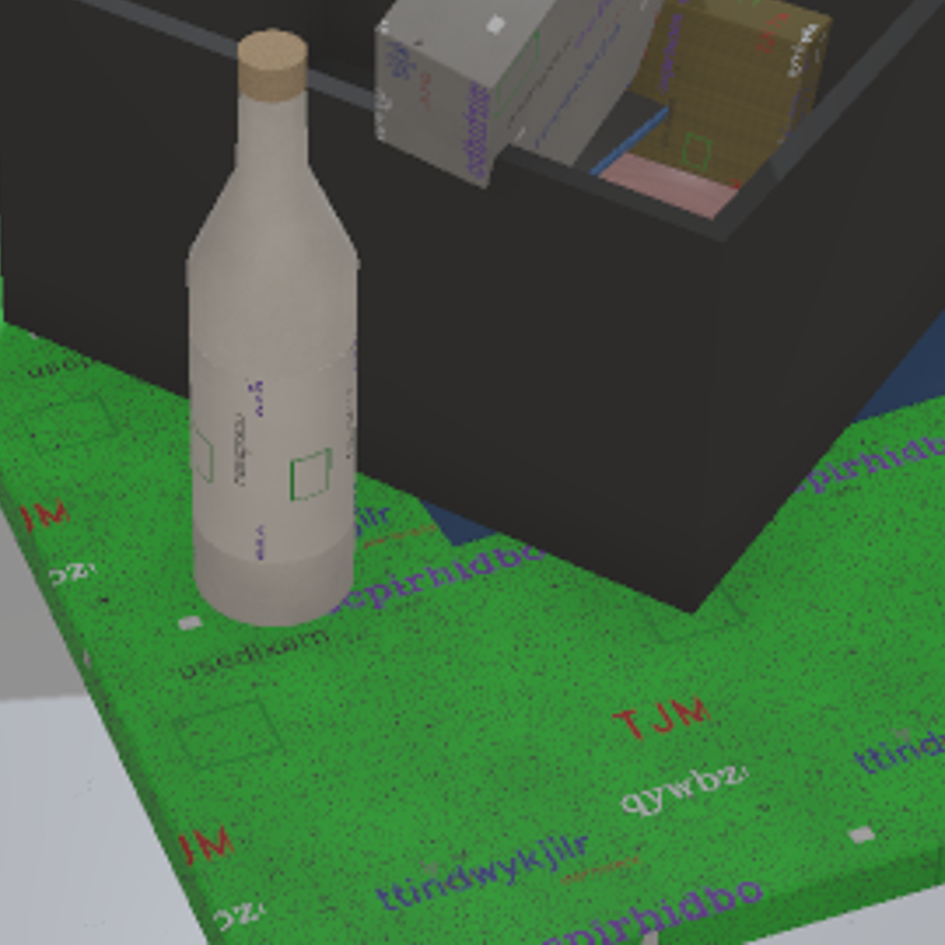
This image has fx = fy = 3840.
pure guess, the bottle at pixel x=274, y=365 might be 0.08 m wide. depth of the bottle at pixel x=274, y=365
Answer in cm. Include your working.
True size ≈ 7.3 cm
Endpoints: (190, 329), (355, 329)
Size in the image = 355 - 190 = 165 px
Depth = focal length × true size / size in the image = 3840 × 7.3 / 165 = 169.9 cm
